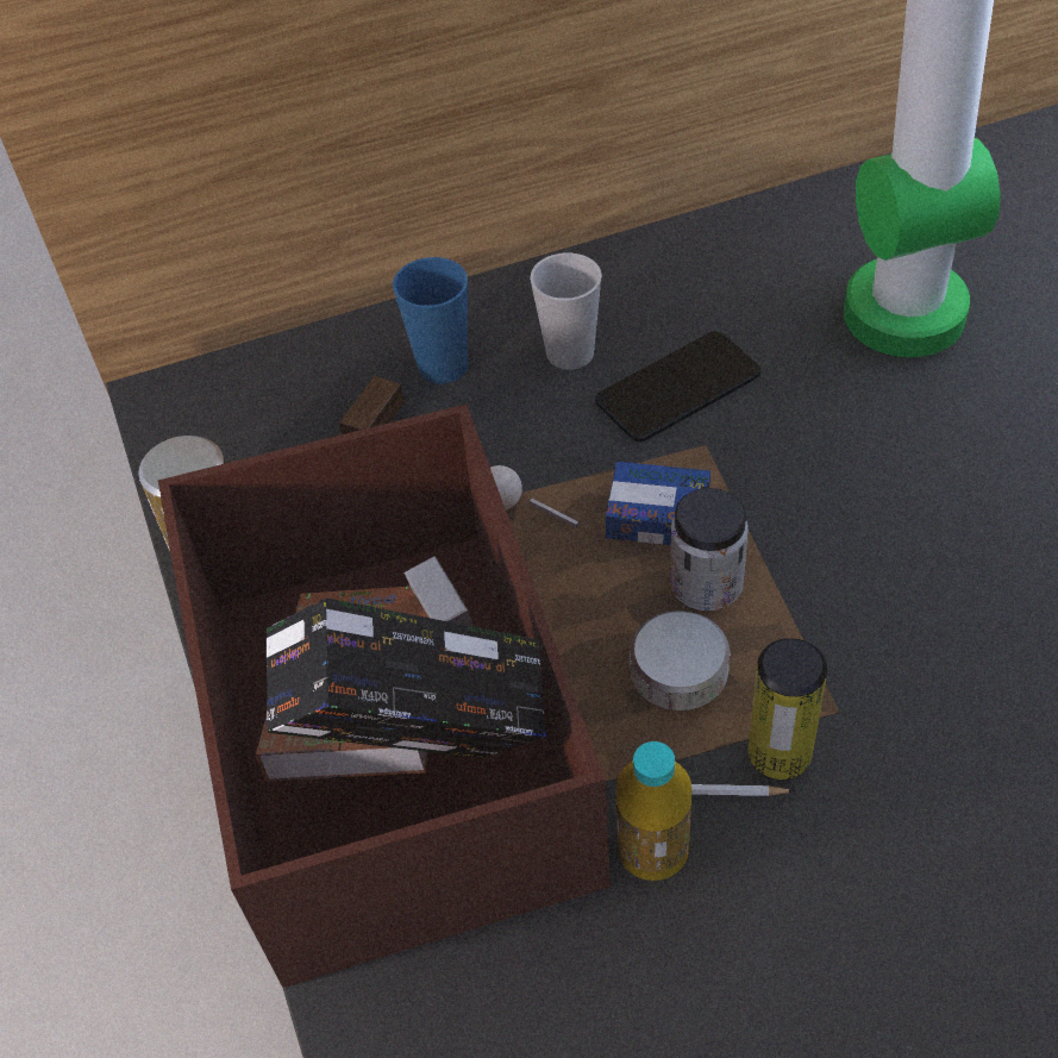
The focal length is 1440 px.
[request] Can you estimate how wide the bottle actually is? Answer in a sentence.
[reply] Measured across, the bottle comes to 5.4 cm.
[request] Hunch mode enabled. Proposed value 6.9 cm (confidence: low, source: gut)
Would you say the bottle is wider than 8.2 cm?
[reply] No
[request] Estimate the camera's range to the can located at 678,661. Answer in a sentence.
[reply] The depth of the can located at 678,661 is 121.5 cm.
